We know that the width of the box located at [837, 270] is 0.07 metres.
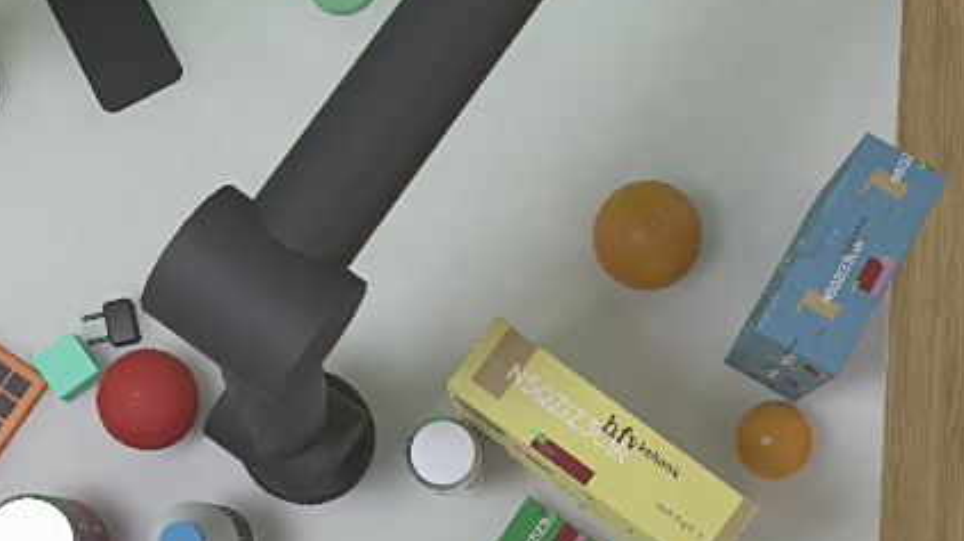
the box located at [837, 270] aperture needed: 0.07 metres
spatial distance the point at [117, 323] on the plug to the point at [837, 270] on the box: 0.57 metres
